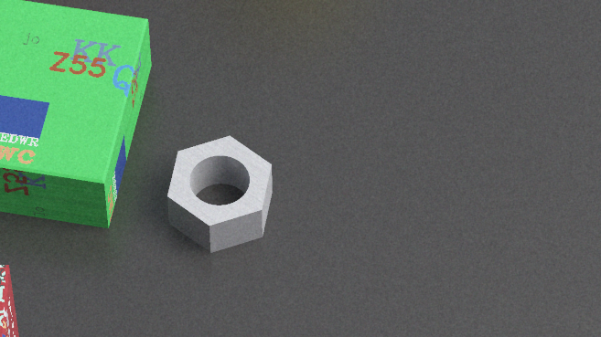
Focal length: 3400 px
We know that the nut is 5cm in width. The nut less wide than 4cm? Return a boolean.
False
